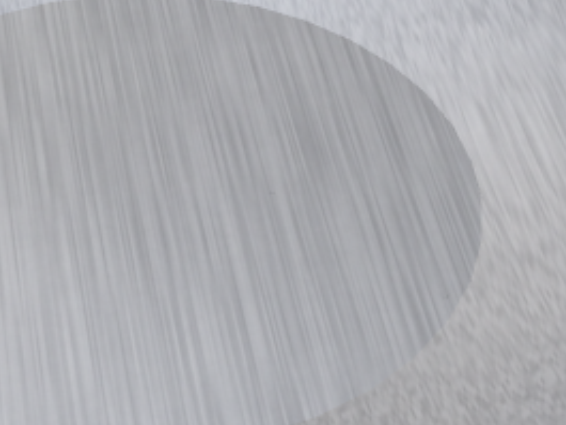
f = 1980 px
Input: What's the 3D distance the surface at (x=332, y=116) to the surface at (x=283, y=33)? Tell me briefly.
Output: I get 34 millimetres.
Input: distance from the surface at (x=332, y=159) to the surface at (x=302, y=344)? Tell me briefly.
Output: Roughly 60 millimetres.
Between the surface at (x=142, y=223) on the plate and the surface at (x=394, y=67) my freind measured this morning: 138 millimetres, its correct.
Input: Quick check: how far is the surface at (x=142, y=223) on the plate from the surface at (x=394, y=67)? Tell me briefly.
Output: It comes to 138 millimetres.
